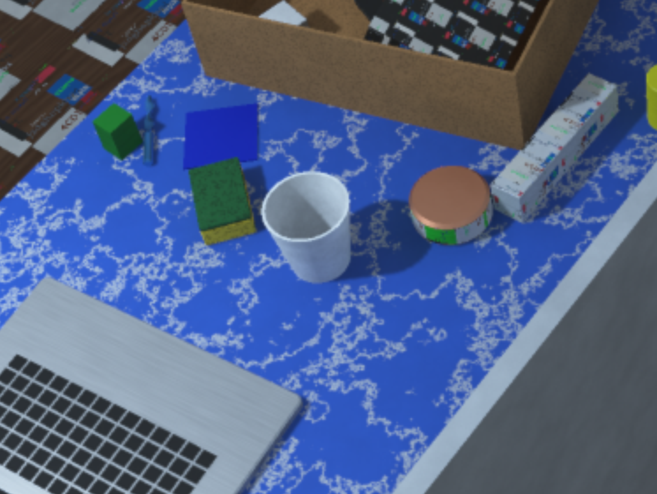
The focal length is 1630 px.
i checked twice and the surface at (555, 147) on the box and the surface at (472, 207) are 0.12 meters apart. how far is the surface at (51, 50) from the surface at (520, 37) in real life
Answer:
approximately 1.67 meters
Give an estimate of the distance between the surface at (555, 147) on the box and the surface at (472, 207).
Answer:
0.12 meters
